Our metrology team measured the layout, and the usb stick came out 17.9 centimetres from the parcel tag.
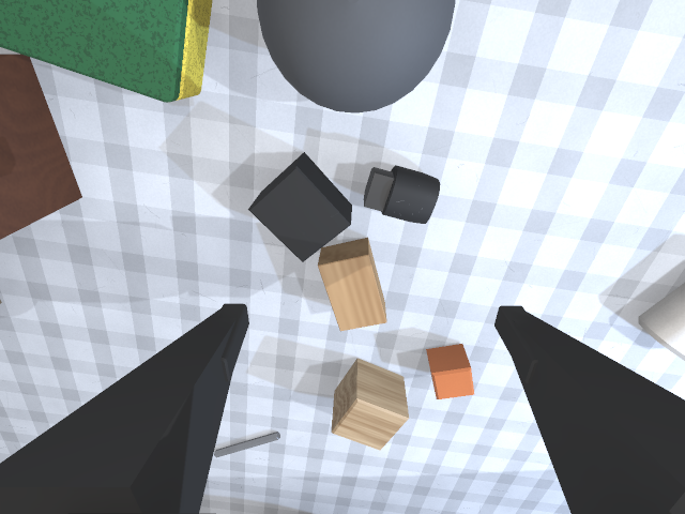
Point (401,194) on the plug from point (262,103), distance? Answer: 6.7 centimetres.
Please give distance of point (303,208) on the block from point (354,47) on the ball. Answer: 6.6 centimetres.
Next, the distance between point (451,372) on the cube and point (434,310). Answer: 3.2 centimetres.
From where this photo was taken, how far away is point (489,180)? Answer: 16 centimetres.
